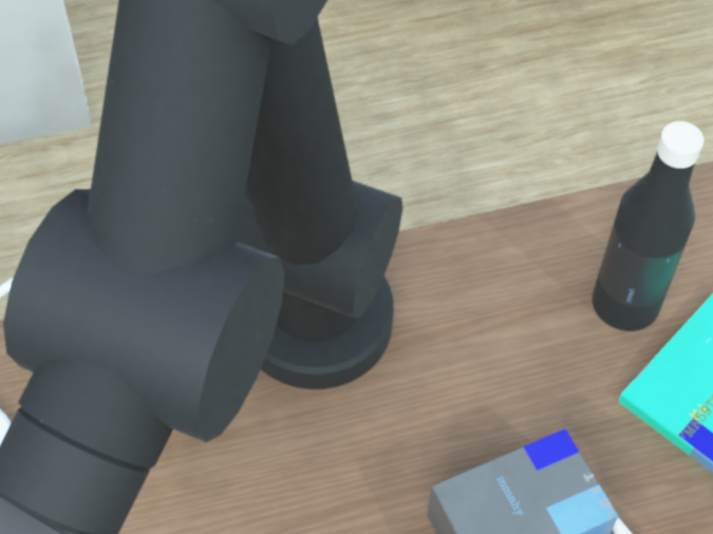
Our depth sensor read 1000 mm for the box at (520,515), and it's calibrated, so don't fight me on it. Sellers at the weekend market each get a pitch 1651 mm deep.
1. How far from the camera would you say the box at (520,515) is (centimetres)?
No need to estimate: it's 100 cm.
